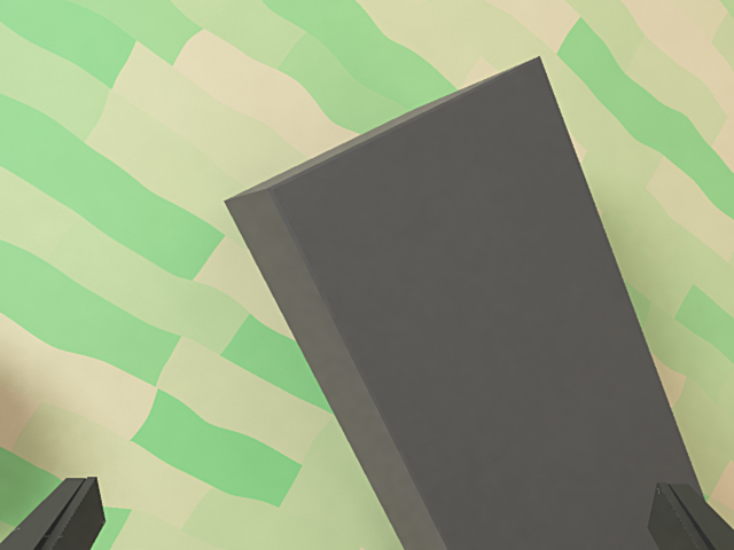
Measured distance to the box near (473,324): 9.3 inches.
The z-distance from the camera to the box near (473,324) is 9.3 inches.
